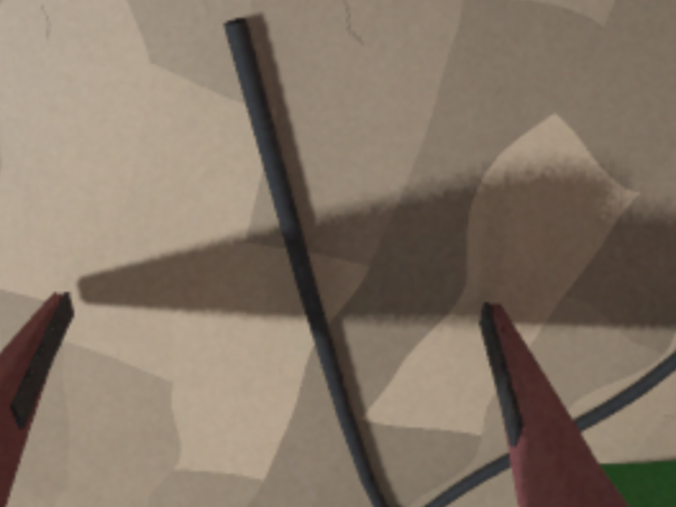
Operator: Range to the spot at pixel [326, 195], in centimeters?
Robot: Roughly 14 centimeters from the viewpoint.
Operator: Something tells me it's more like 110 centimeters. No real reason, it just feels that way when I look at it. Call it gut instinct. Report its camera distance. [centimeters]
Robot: Estimated at 14 centimeters.
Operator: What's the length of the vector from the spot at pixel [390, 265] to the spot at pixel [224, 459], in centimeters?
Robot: Around 8.3 centimeters, point to point.
